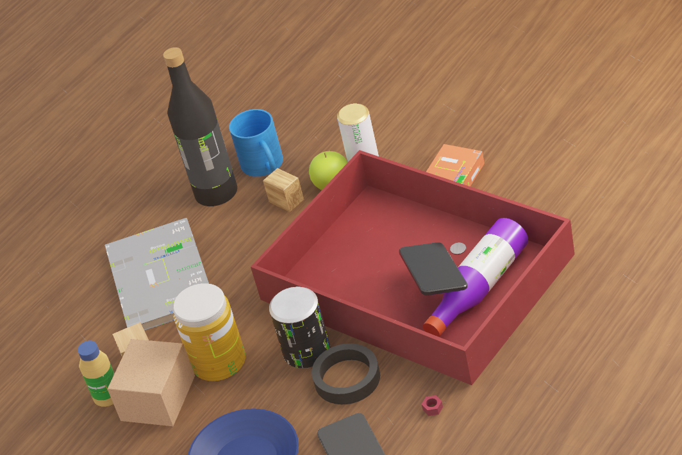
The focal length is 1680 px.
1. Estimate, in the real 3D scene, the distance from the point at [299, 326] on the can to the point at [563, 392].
40 centimetres.
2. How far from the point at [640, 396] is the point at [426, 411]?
31 centimetres.
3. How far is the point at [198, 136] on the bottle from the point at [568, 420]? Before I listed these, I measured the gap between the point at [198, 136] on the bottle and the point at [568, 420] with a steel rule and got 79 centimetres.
79 centimetres.
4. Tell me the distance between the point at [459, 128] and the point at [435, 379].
57 centimetres.
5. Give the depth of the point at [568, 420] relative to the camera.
238 centimetres.
